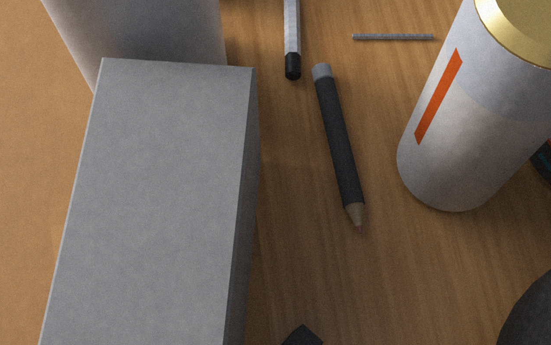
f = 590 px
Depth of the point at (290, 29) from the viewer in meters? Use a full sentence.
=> Along the camera's viewing axis, the point at (290, 29) is 0.324 meters out.
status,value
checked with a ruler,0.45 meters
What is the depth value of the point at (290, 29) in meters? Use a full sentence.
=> The z-distance from the camera to the point at (290, 29) is 0.45 meters.
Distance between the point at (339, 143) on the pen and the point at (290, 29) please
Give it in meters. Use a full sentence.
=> Between the point at (339, 143) on the pen and the point at (290, 29), the distance is 0.104 meters.
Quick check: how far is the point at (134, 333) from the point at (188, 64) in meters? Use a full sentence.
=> The direct distance between the point at (134, 333) and the point at (188, 64) works out to 0.137 meters.
